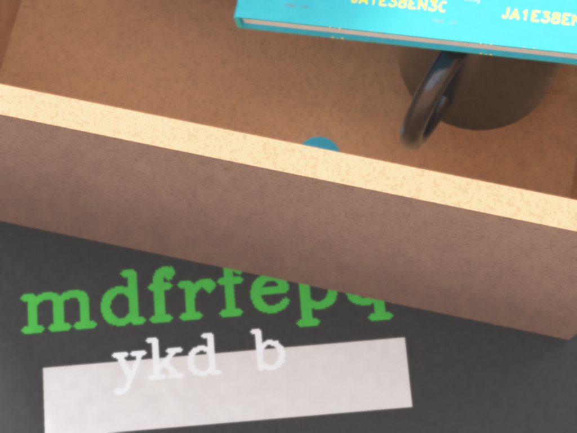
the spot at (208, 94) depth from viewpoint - 59 cm.
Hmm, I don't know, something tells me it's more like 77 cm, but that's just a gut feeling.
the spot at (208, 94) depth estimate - 59 cm.
